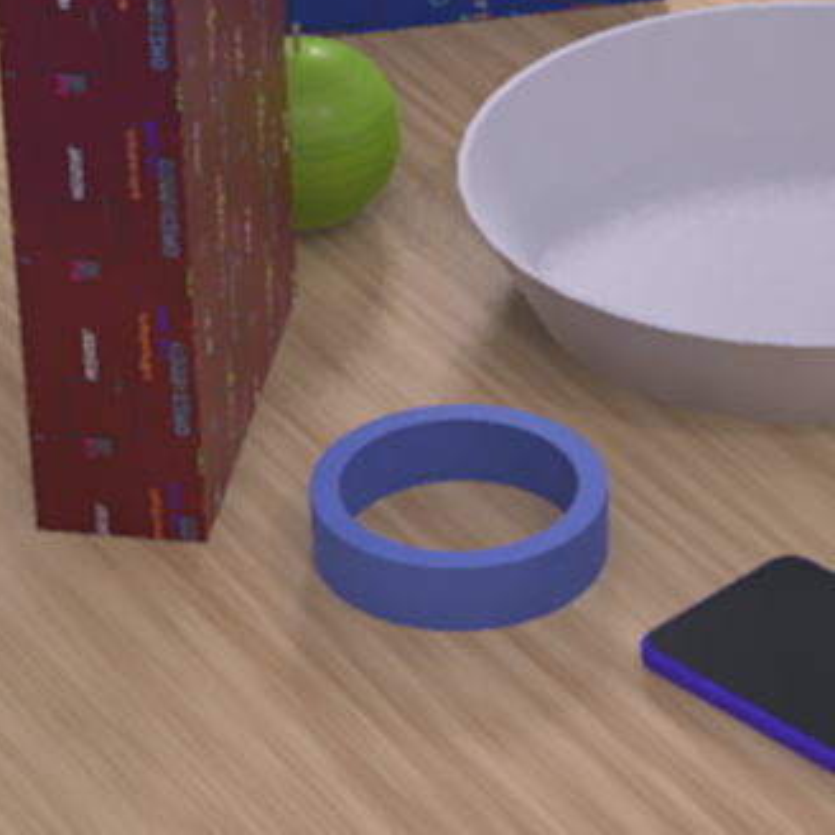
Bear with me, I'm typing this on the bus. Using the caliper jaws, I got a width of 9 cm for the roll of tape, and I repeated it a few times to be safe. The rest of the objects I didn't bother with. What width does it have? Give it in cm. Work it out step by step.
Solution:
Real size ~ 9.0 cm, as given
Answer: 9.0 cm
